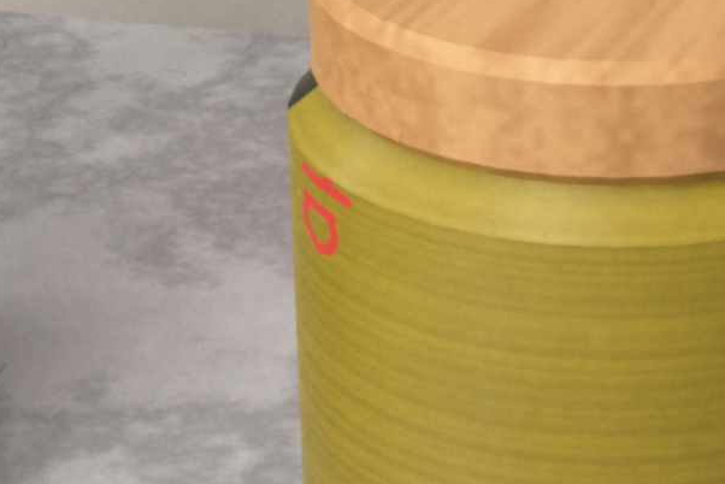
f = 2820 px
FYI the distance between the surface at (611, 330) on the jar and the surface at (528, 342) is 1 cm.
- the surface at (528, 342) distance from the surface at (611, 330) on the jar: 1 cm
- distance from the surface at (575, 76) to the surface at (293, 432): 16.7 cm
